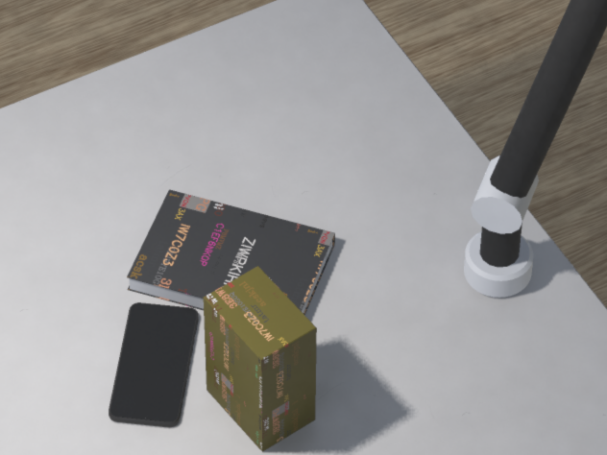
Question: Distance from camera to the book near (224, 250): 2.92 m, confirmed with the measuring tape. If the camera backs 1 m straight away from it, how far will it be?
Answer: 3.92 m

